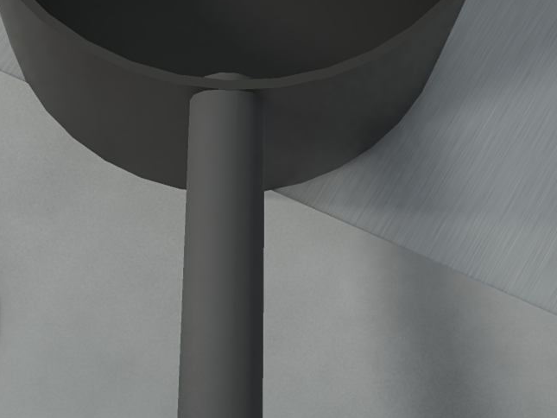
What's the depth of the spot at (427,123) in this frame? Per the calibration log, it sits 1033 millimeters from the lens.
1033 millimeters, as you mentioned.

